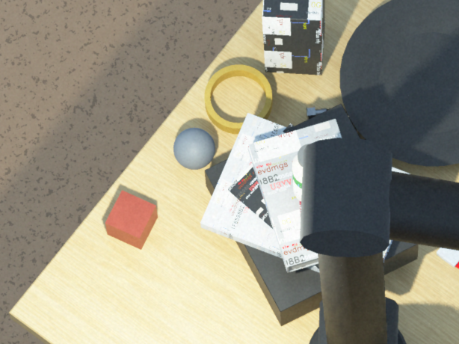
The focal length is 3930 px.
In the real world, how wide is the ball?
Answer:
0.06 m.
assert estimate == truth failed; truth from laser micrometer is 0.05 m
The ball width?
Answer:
0.05 m.
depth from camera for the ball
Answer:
4.77 m.
